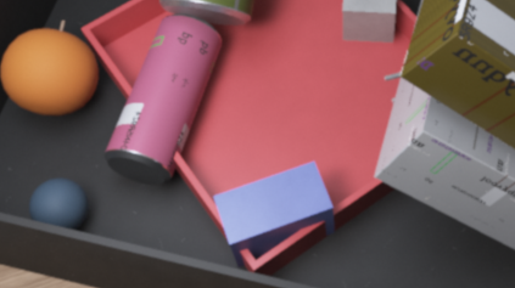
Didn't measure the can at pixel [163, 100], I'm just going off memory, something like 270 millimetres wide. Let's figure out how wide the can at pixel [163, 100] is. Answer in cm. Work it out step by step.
Distance: about 65.7 cm
Opposite edges: (134, 86), (195, 111)
Size in the image = sqrt((195 - 134)^2 + (111 - 86)^2) = 66 px
Focal length: about 840 px
Actual size = distance * size in the image / focal length = 65.7 * 66 / 840 = 5.2 cm
